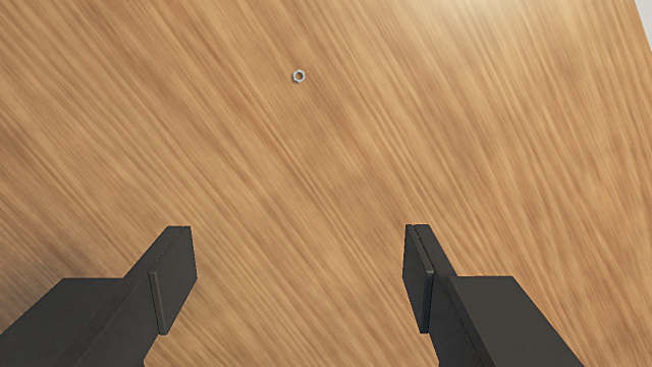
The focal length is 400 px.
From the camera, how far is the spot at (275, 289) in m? Depth: 0.428 m.
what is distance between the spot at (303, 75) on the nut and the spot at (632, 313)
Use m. Approximately 0.449 m.
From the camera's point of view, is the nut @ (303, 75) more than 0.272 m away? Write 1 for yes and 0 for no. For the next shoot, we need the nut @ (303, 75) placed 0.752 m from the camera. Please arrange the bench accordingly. 1
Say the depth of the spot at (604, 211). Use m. Somewhere near 0.407 m.
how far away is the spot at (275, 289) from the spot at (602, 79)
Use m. Roughly 0.376 m in a straight line.
